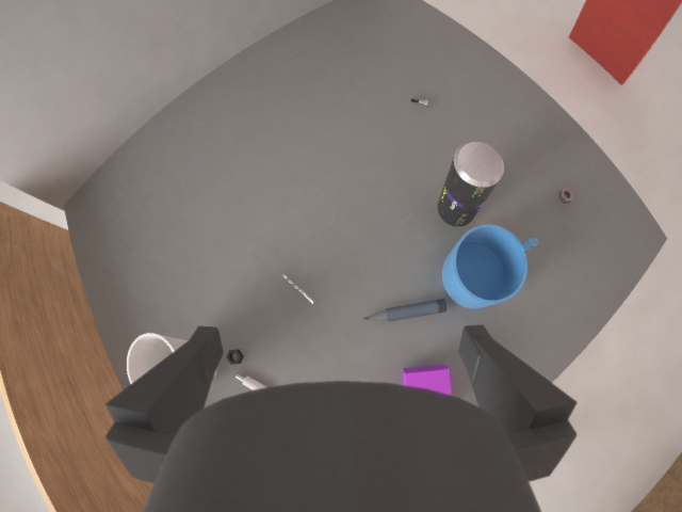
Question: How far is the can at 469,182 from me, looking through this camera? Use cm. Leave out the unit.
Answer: 30.1

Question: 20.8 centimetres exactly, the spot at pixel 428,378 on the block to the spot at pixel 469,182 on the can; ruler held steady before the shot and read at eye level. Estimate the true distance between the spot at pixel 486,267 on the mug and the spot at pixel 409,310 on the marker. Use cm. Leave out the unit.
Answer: 11.7

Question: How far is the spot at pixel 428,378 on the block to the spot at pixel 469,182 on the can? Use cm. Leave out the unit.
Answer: 20.8

